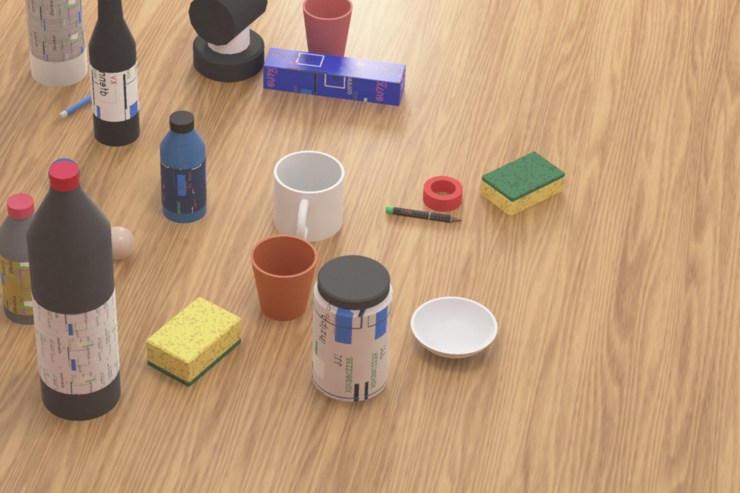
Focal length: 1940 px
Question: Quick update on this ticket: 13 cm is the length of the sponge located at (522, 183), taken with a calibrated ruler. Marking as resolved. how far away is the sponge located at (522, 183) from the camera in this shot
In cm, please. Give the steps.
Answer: True size = 13.0 cm (as stated)
Opposite edges: (488, 199), (556, 166)
Apparent size = sqrt((556 - 488)**2 + (199 - 166)**2) = 76 px
Depth = focal length * true size / apparent size = 1940 * 13.0 / 76 = 331.8 cm
